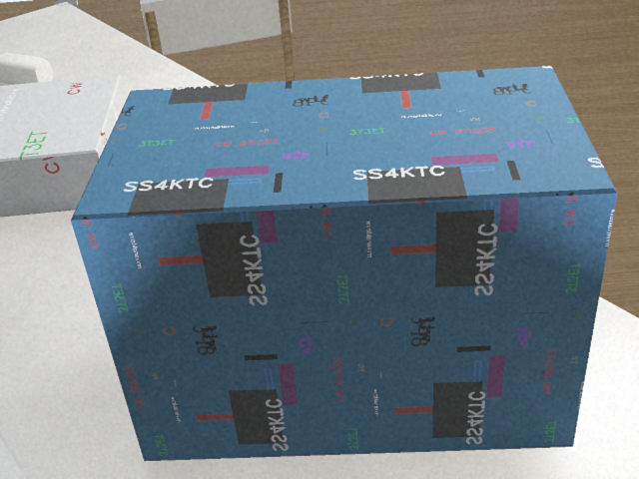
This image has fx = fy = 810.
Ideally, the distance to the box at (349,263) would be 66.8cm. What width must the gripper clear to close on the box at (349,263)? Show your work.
Depth ≈ 18.5 cm
Edges: (87, 272), (606, 255)
Size in the image = √((606 - 87)² + (272 - 255)²) = 519 px
Physical size = depth · size in the image / focal length = 18.5 · 519 / 810 = 11.9 cm
